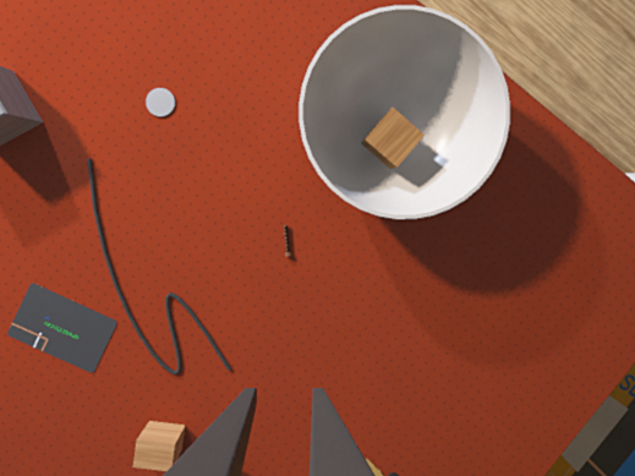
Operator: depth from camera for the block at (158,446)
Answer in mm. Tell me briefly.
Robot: It's about 423 mm away.
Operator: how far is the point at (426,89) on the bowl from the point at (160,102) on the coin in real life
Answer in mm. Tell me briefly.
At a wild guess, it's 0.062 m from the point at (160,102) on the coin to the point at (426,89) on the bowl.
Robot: ~242 mm
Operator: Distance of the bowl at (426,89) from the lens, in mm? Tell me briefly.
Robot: Roughly 416 mm from the viewpoint.
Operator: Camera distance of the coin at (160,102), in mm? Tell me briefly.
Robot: 420 mm.
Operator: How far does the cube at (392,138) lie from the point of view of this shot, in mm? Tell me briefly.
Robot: About 386 mm.
